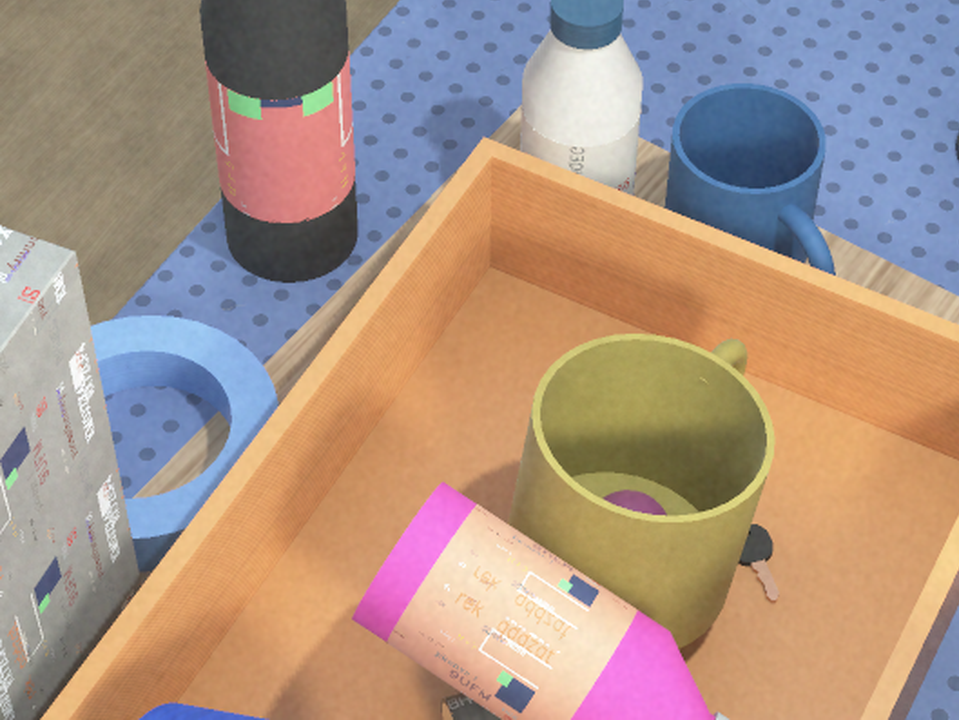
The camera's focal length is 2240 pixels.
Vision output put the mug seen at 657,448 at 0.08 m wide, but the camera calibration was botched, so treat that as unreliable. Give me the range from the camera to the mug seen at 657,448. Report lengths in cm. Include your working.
Actual size ≈ 8.8 cm
Edge pixels: (525, 433), (754, 509)
Size in the image = √((754 - 525)² + (509 - 433)²) = 241 px
Depth = focal length × actual size / size in the image = 2240 × 8.8 / 241 = 81.8 cm
